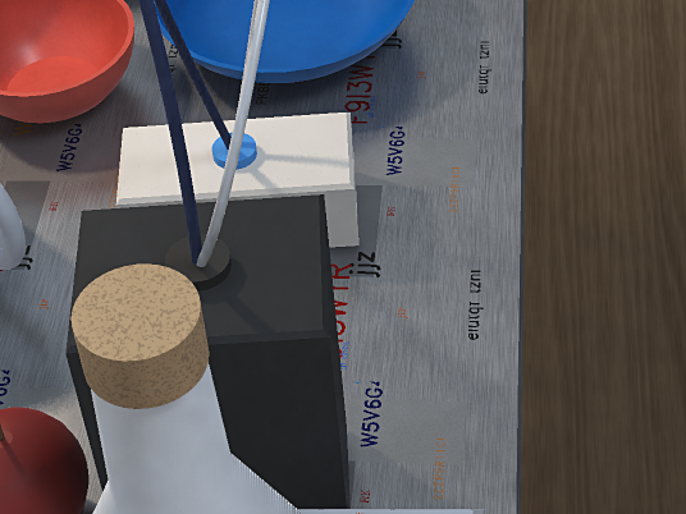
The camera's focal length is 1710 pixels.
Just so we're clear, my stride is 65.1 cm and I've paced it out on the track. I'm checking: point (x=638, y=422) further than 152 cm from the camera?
Yep

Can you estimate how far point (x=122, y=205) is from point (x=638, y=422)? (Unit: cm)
111.1 cm

